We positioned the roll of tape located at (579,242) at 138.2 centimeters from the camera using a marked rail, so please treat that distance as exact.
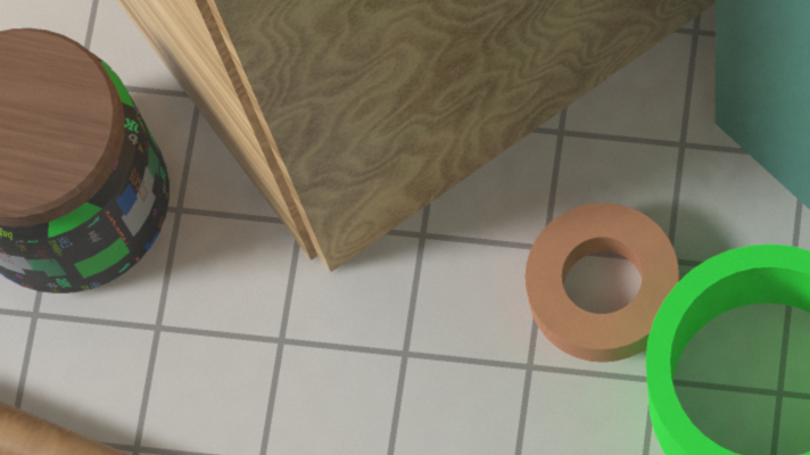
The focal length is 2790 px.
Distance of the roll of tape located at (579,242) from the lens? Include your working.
Depth ≈ 138.2 cm (your figure)
So the depth is 138.2 cm.
